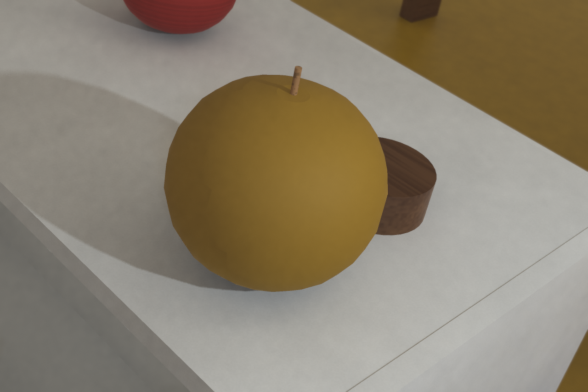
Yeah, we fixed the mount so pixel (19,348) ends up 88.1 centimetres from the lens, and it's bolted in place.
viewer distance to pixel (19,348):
88.1 centimetres
